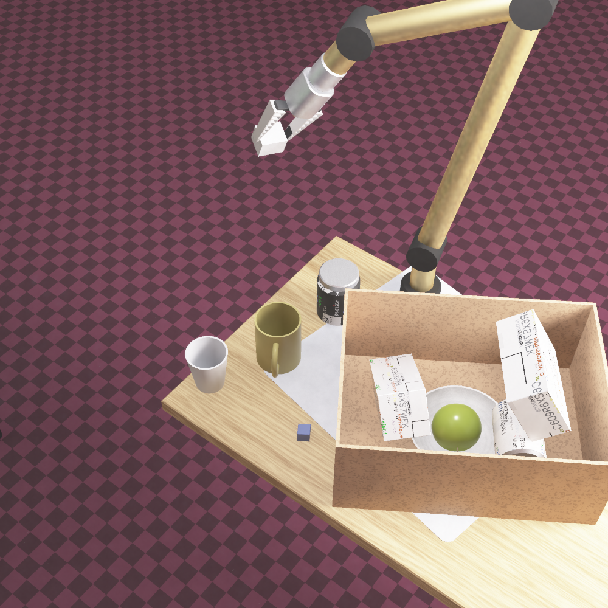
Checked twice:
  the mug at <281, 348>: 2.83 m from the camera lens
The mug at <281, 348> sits 2.83 m from the camera.
